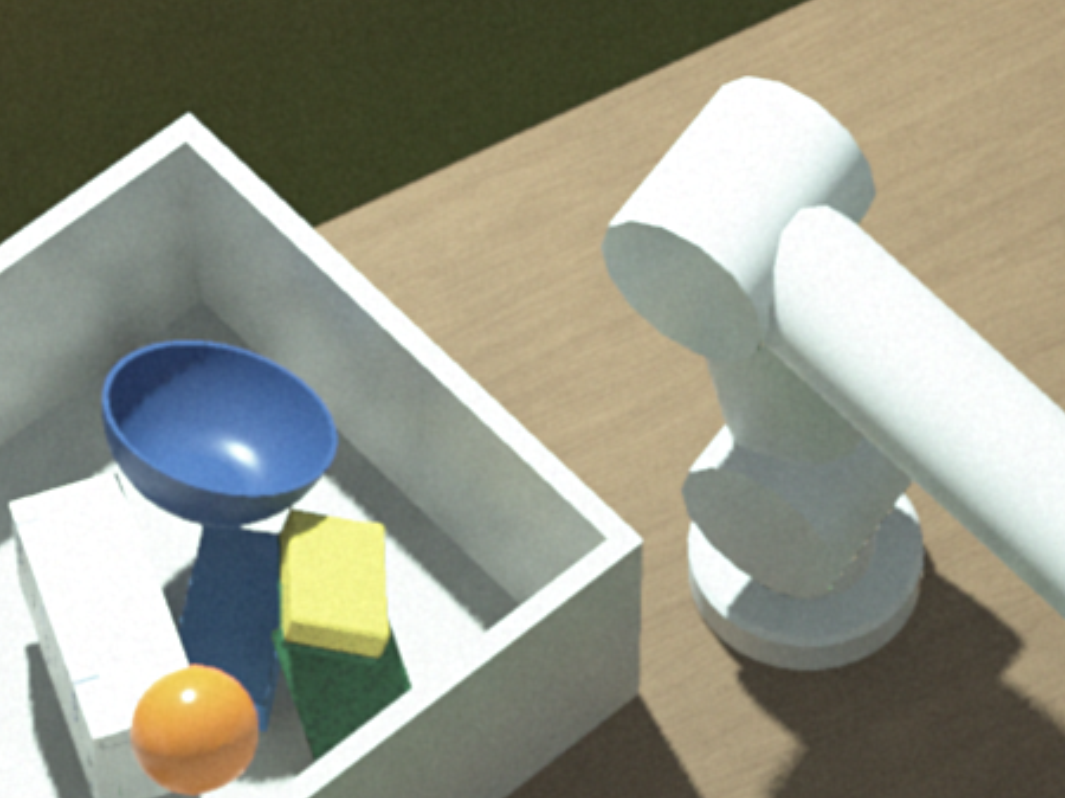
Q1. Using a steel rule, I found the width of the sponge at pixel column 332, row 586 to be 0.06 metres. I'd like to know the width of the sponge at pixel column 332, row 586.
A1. 0.06 metres wide.

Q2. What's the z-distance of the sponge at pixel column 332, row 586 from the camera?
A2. 3 metres.

